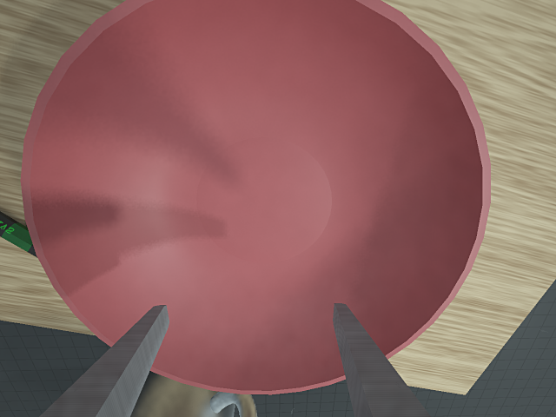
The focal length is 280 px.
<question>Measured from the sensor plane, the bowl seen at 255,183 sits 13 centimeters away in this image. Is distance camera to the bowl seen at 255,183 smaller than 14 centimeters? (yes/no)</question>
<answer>yes</answer>
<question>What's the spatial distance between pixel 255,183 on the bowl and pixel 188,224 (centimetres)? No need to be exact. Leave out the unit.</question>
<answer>4</answer>
